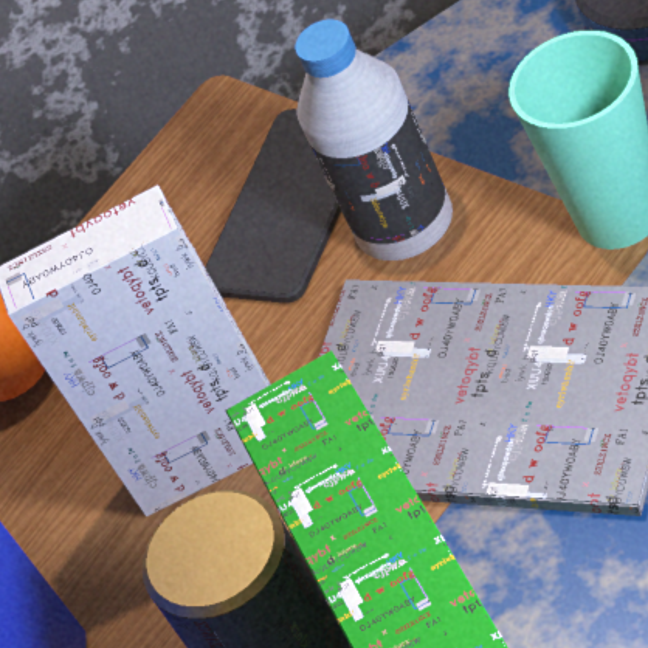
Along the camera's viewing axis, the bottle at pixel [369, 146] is 1.27 m out.
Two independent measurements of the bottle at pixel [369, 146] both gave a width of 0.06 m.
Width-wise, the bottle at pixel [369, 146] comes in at 0.06 m.
